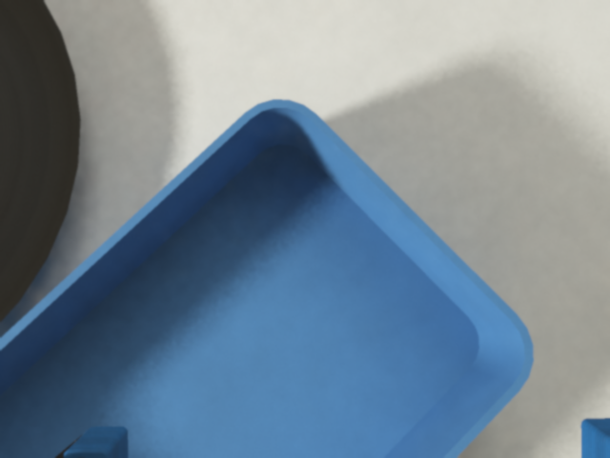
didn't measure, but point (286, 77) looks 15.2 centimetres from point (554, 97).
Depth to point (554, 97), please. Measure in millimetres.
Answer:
299
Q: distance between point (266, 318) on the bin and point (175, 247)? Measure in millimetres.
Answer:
55
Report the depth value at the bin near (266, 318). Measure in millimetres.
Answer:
280
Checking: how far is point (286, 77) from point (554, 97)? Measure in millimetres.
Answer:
137
